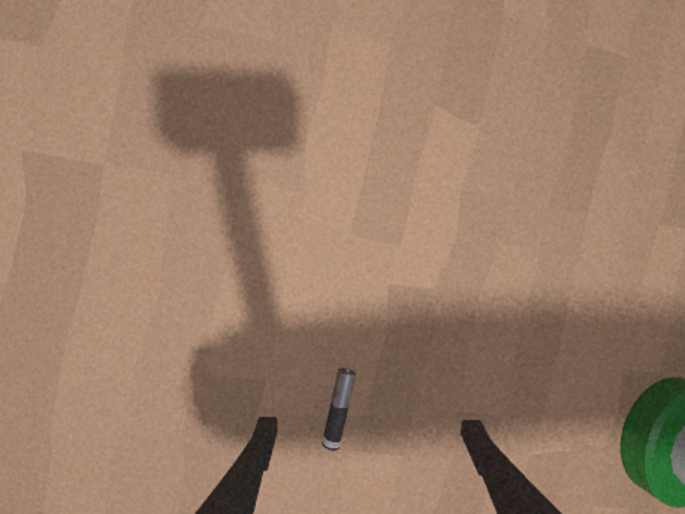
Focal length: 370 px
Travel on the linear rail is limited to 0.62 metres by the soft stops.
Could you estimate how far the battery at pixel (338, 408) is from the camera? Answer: approx. 0.21 metres
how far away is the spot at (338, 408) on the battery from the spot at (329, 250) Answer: approx. 0.09 metres
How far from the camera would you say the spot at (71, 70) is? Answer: approx. 0.16 metres
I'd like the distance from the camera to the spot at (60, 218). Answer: approx. 0.17 metres
